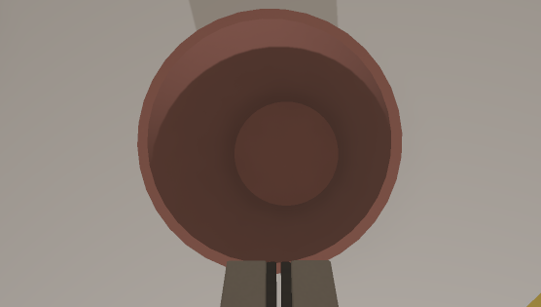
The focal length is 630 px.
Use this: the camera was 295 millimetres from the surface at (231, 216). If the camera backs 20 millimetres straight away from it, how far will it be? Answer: 315 millimetres
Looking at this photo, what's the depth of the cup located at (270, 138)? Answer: about 375 millimetres
